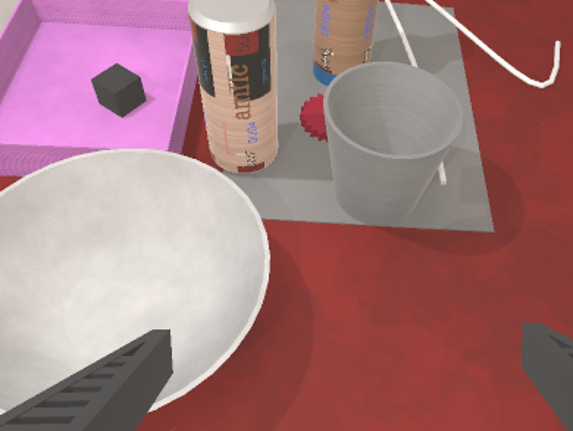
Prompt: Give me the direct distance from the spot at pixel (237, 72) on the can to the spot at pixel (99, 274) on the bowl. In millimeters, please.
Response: 160

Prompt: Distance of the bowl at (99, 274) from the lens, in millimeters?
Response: 386

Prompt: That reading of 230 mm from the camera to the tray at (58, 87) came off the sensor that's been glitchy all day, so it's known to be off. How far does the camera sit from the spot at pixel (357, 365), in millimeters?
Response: 350

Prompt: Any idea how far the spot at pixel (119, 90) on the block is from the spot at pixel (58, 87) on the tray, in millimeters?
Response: 73

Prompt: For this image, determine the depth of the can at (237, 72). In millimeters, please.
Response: 359

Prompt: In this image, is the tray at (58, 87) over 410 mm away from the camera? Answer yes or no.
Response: Yes.

